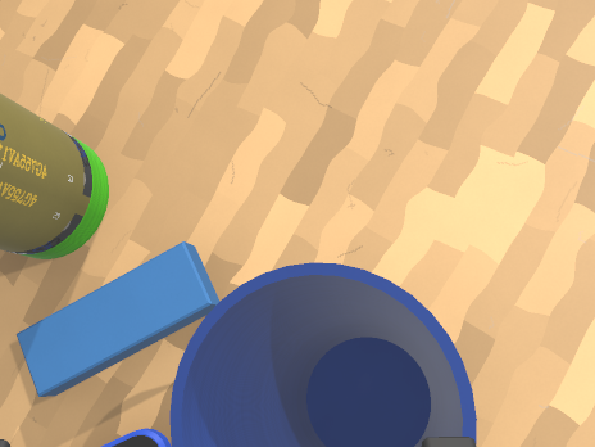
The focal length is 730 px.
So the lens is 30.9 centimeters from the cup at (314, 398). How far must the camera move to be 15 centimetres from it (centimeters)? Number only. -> 15.9
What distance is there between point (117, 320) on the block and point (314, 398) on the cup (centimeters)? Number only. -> 9.3
